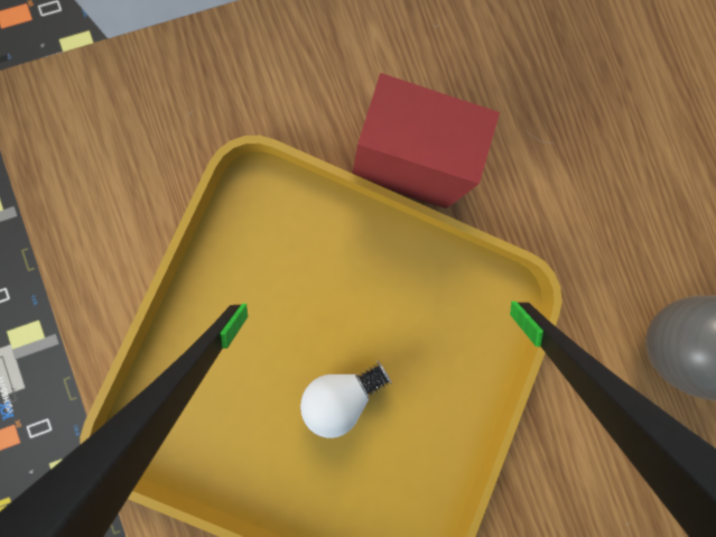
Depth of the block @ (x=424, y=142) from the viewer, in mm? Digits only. 218
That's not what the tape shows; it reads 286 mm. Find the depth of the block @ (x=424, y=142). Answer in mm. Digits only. 286
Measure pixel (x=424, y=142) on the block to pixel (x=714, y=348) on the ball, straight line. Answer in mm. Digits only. 257
